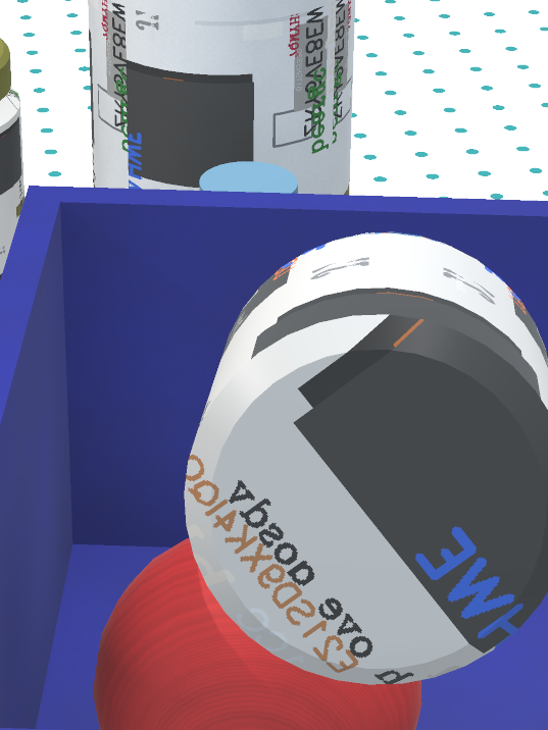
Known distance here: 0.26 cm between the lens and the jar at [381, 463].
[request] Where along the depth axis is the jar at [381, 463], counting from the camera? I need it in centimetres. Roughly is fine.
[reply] 0.26 cm can't be right. It looks like about 50 cm.
